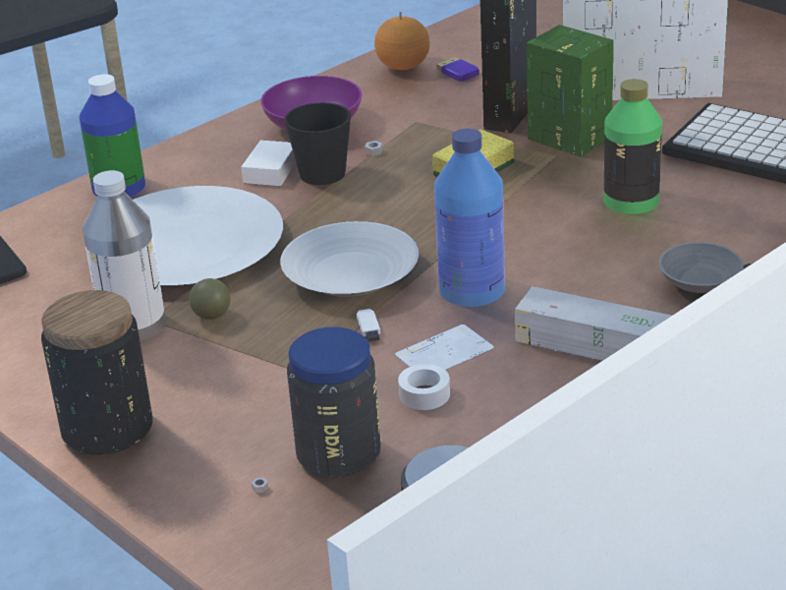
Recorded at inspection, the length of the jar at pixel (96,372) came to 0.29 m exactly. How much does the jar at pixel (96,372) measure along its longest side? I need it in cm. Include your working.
True size = 29.0 cm, as given
There's nothing to calculate: the length is 29.0 cm.
